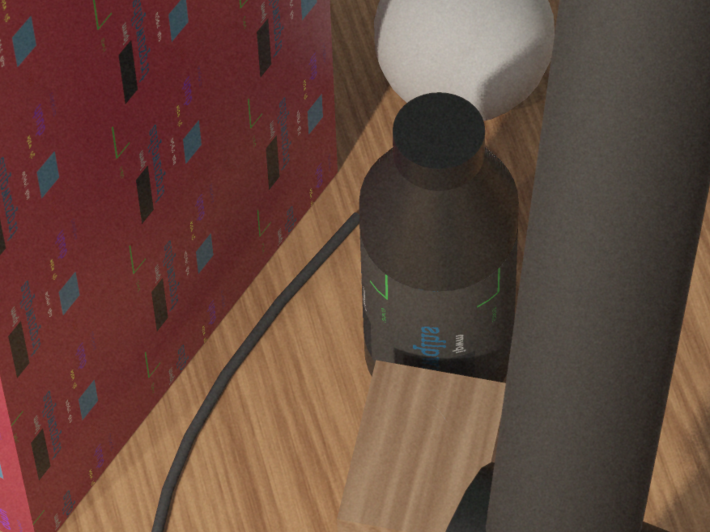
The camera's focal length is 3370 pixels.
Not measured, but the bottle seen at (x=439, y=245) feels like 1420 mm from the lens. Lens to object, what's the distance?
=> Maybe 1108 mm.
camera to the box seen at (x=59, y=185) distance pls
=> The box seen at (x=59, y=185) sits about 1032 mm away.
